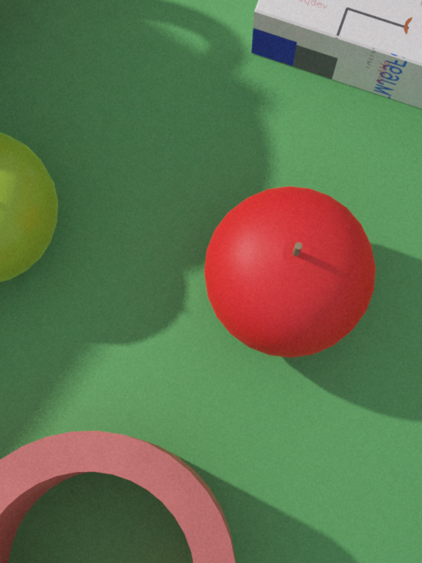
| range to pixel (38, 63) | 376 mm |
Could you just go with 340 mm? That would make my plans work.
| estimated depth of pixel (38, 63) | 376 mm |
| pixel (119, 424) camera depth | 342 mm |
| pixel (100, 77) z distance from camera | 374 mm |
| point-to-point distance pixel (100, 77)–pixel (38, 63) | 29 mm |
